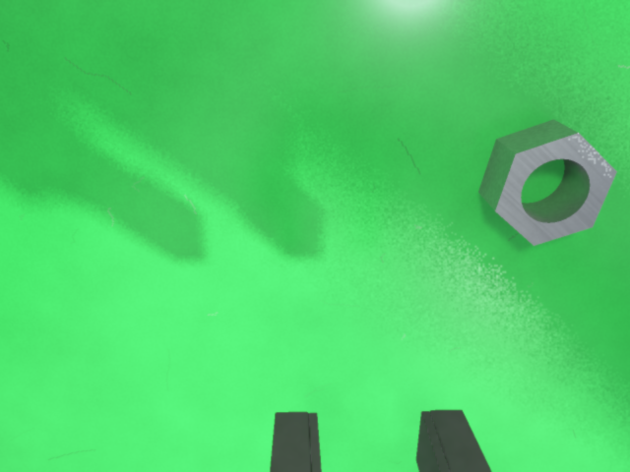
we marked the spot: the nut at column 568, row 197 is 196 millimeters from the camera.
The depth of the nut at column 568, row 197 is 196 millimeters.
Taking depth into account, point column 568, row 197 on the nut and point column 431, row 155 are 48 millimeters apart.
